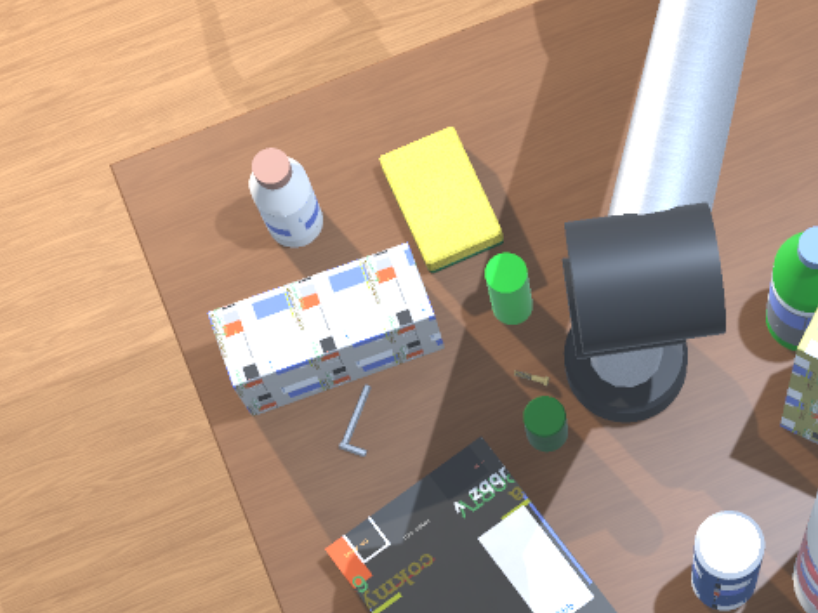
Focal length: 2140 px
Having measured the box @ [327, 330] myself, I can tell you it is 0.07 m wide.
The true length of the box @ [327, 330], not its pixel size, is 0.12 m.
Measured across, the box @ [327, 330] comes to 0.07 m.
